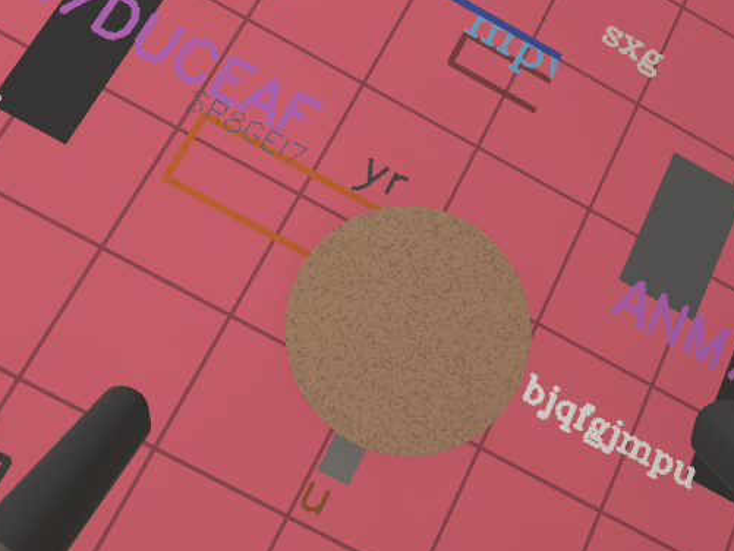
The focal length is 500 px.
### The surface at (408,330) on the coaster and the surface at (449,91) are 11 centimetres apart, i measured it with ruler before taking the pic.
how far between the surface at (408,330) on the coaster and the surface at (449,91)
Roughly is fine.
That's given as 11 centimetres.

